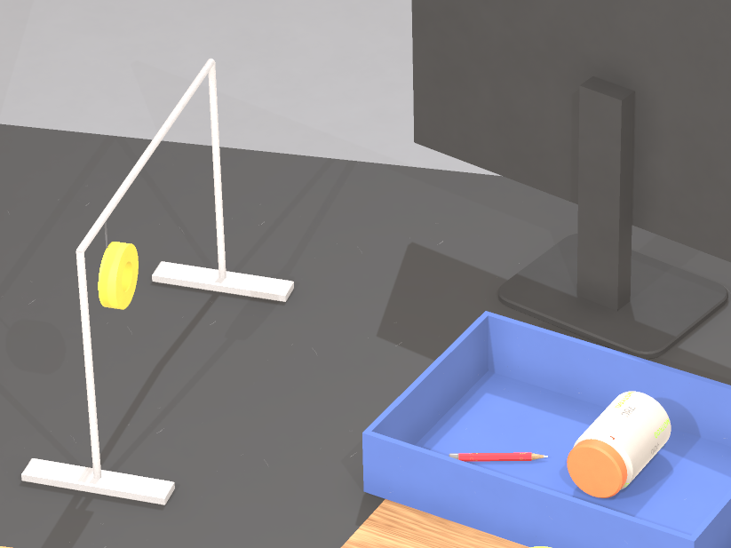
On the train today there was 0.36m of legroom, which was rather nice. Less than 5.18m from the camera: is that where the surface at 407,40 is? no
